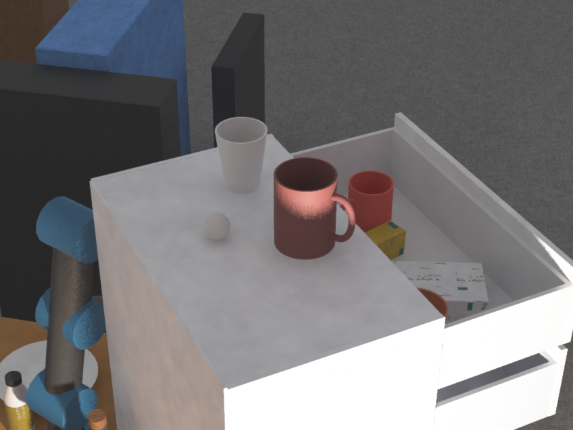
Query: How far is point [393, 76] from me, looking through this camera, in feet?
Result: 17
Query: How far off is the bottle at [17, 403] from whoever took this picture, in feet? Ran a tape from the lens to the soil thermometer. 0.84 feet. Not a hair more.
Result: 7
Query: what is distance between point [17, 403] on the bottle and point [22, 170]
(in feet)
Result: 4
